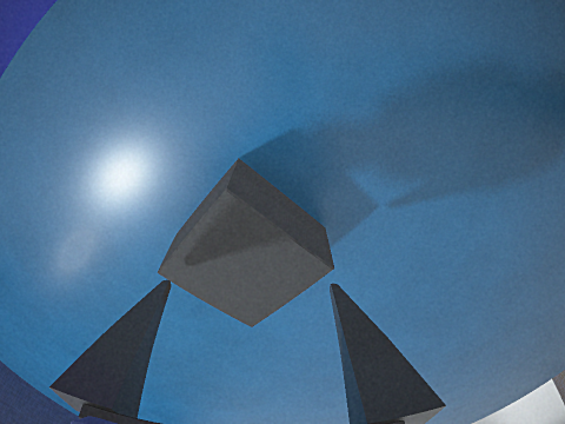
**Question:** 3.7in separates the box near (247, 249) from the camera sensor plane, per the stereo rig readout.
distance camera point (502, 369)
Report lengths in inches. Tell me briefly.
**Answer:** Seen from the camera, point (502, 369) lies at a depth of 9.4in.

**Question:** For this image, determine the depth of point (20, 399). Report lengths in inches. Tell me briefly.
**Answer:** Point (20, 399) sits 11.3in from the camera.

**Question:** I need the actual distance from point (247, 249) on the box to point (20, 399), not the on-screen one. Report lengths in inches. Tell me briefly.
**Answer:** Between point (247, 249) on the box and point (20, 399), the distance is 25.5in.

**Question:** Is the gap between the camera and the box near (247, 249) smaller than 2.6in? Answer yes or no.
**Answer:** no

